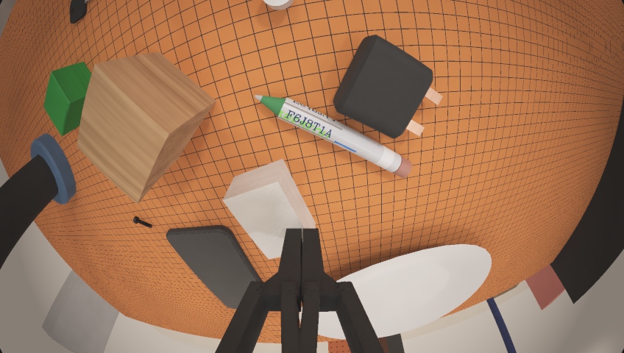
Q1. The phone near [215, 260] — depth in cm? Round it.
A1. 19 centimetres.

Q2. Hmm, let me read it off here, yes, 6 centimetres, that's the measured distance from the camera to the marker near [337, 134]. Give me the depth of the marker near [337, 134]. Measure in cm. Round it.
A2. 6 centimetres.

